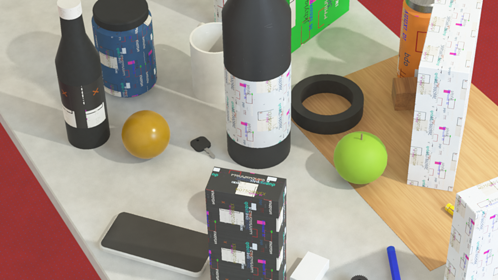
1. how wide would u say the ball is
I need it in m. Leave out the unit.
0.07
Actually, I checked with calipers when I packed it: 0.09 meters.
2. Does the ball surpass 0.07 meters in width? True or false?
true
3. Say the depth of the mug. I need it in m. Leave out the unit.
2.27
